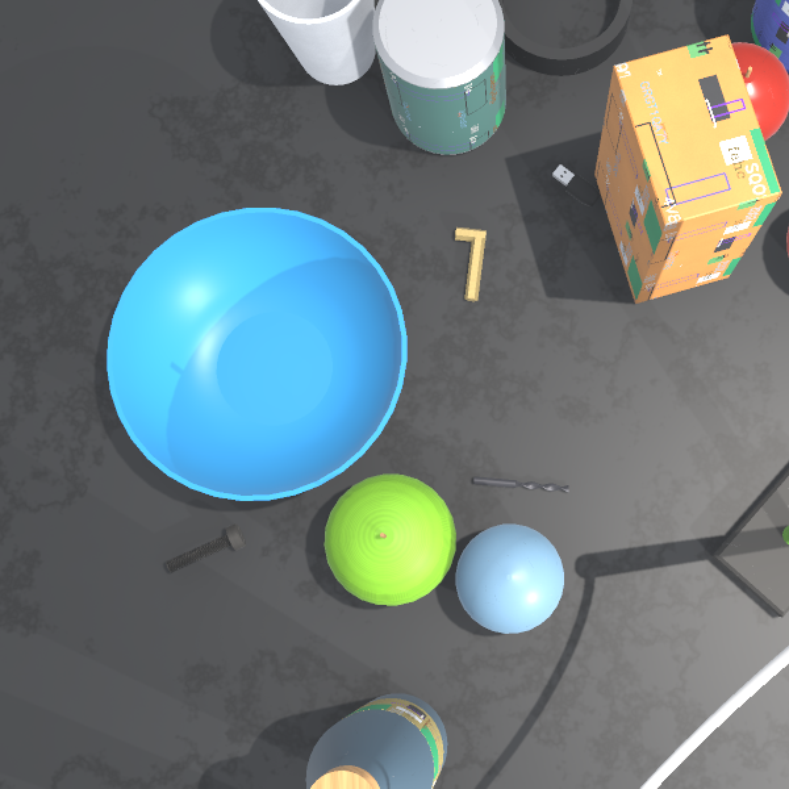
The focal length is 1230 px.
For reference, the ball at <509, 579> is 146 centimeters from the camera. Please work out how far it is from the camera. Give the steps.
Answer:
Distance from the camera: about 146.0 cm (from the question)
No estimate is needed, so the answer is 146.0 cm.
